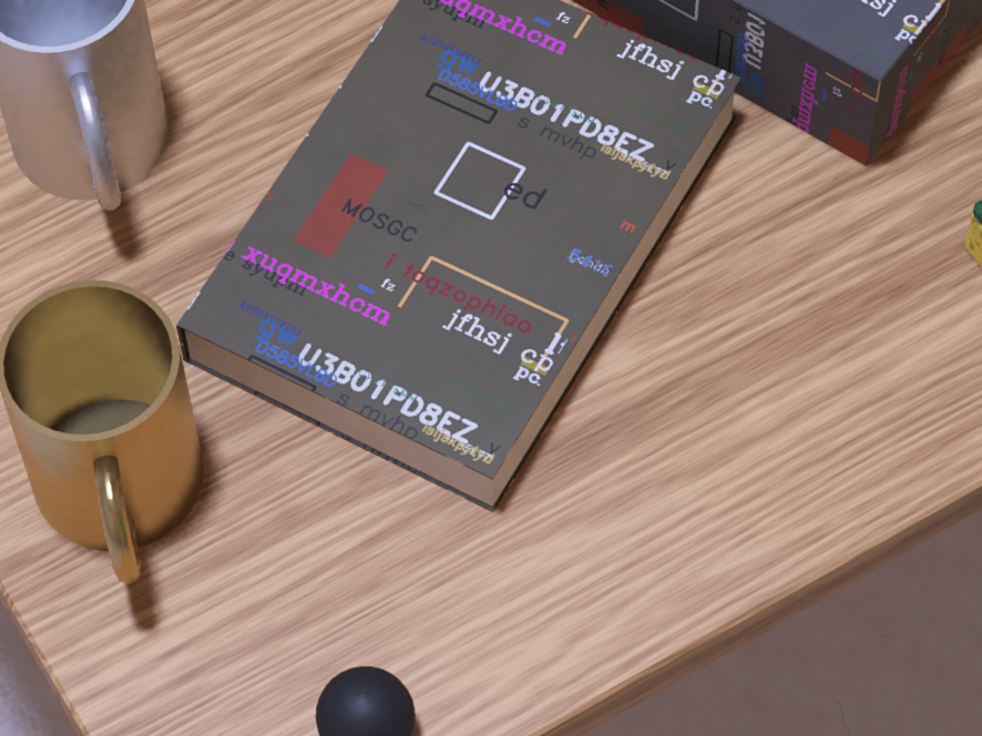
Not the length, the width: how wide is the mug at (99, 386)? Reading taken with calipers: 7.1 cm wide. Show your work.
Actual size ≈ 7.1 cm (from the question)
Answer: 7.1 cm
